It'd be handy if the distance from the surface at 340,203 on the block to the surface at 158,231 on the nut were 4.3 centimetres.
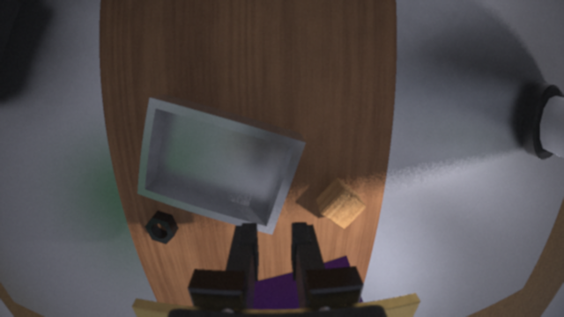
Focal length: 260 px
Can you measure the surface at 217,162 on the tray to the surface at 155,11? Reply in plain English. A string stretched from the surface at 217,162 on the tray to the surface at 155,11 would measure 13 centimetres.
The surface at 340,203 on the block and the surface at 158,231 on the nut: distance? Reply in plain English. A straight line from the surface at 340,203 on the block to the surface at 158,231 on the nut would be 16.5 centimetres long.
